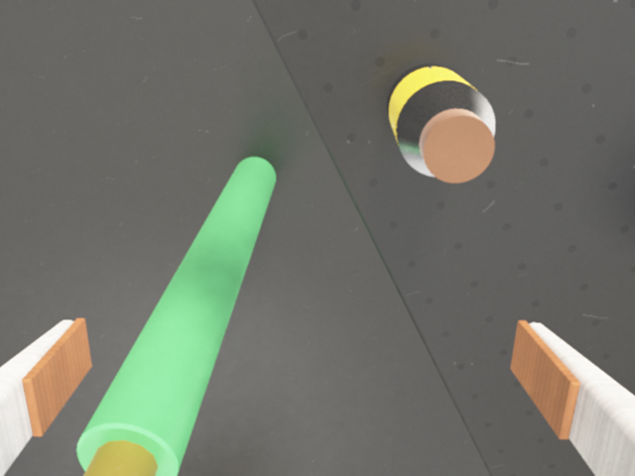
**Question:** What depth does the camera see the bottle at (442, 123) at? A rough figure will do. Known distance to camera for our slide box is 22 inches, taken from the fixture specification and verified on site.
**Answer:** approx. 8 inches

